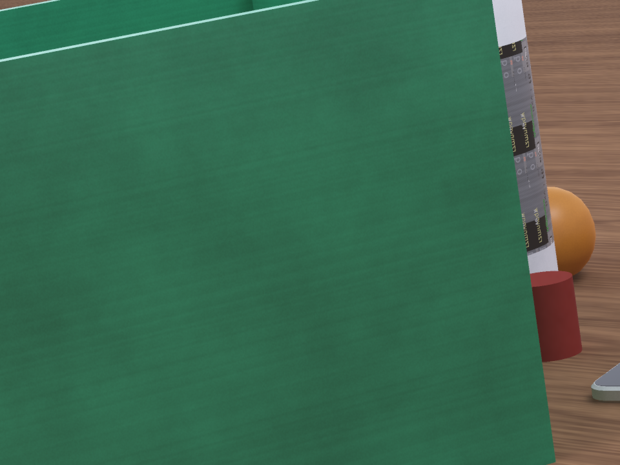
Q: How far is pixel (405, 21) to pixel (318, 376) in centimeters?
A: approximately 15.3 cm
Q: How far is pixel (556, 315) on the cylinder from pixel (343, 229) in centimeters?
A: approximately 25 cm
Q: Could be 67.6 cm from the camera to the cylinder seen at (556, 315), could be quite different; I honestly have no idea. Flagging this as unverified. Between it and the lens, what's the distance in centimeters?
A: approximately 119.4 cm
